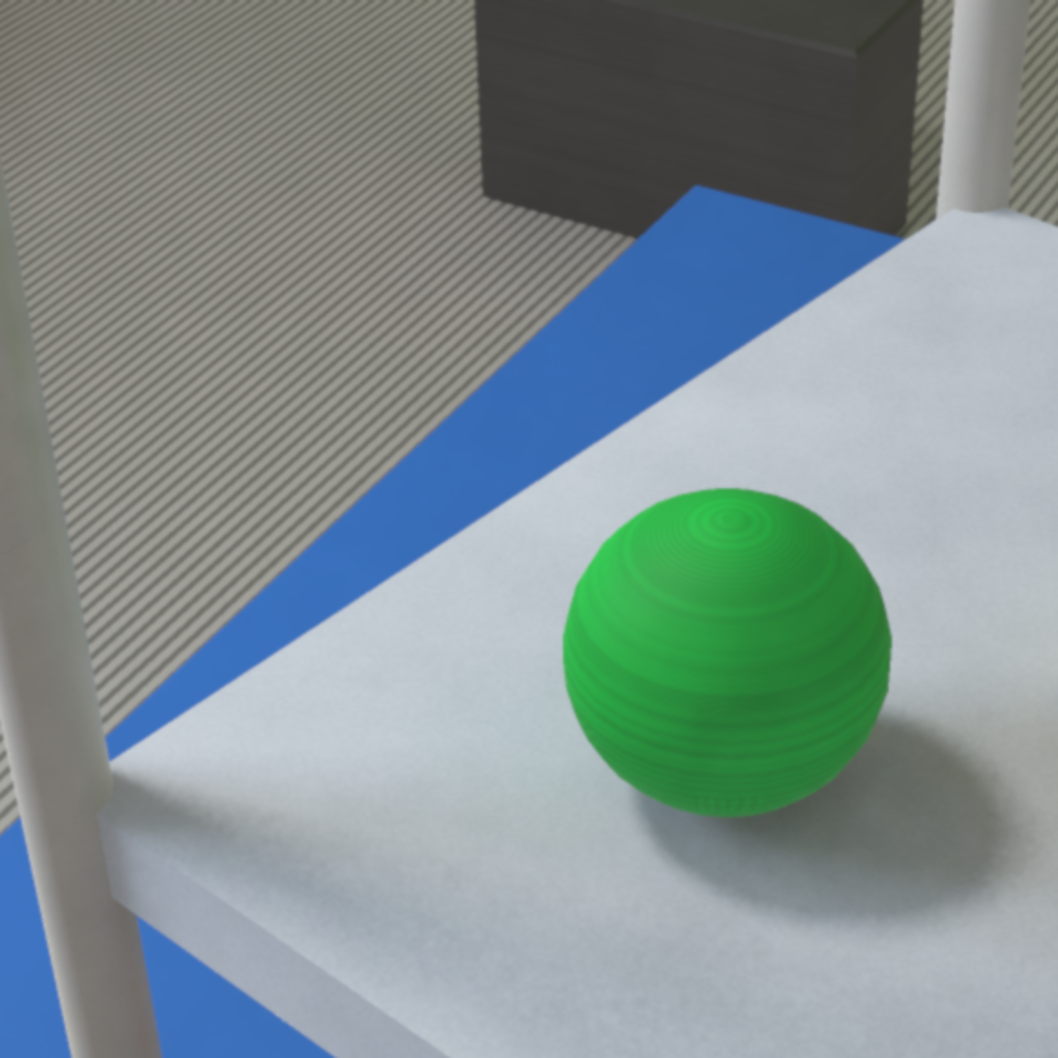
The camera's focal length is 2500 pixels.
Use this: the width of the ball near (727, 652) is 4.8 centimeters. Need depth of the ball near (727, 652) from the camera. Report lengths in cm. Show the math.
Physical size ≈ 4.8 cm (your figure)
Opposite edges: (563, 652), (891, 652)
Size in pixels = 891 - 563 = 328 px
Distance from the camera = focal length × physical size / size in pixels = 2500 × 4.8 / 328 = 36.6 cm
